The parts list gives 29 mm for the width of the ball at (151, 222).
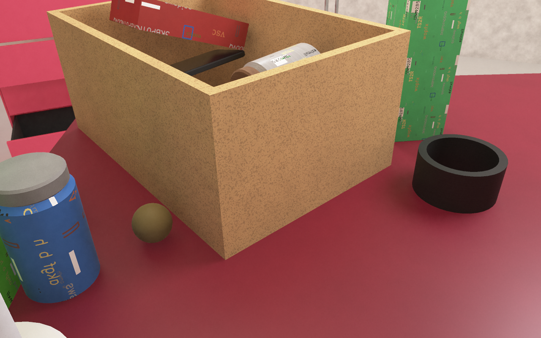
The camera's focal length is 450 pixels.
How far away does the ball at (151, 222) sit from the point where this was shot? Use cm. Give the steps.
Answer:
True span ~ 2.9 cm (from the question)
Endpoints: (131, 223), (172, 223)
Apparent span = 172 - 131 = 41 px
Depth = focal length * true span / apparent span = 450 * 2.9 / 41 = 31.8 cm
